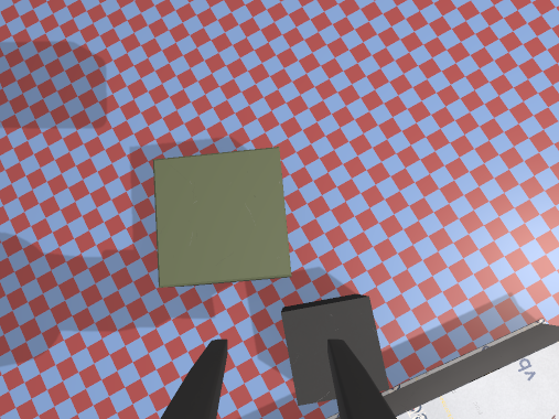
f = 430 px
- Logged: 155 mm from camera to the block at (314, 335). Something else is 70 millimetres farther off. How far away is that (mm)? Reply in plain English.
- That would be 225 millimetres.
